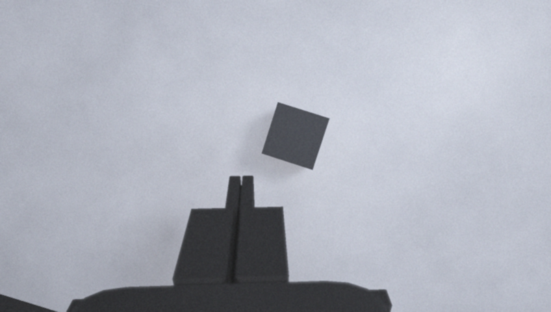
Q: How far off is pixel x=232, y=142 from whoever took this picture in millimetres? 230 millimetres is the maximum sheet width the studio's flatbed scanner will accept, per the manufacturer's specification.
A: About 214 millimetres.
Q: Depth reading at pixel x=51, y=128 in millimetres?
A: Close to 223 millimetres.
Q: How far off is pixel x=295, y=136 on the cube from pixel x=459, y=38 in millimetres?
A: It's about 119 millimetres.
